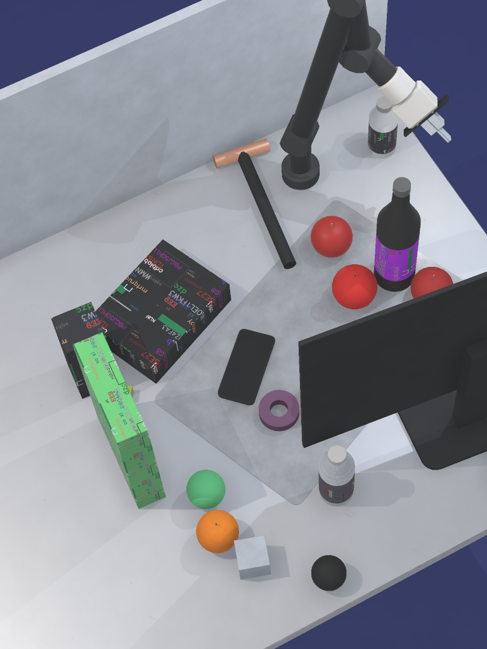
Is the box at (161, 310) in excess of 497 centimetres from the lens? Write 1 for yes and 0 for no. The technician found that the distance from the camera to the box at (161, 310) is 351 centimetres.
0

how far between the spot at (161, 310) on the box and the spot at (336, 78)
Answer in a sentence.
It comes to 80 centimetres.

